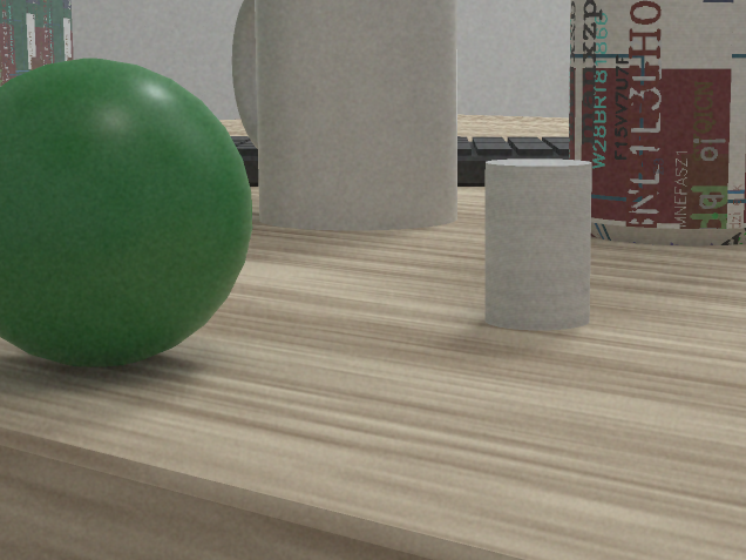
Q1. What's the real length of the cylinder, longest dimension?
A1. around 36 millimetres

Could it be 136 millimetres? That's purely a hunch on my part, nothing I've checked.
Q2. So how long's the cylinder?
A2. around 36 millimetres

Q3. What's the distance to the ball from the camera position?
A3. around 231 millimetres

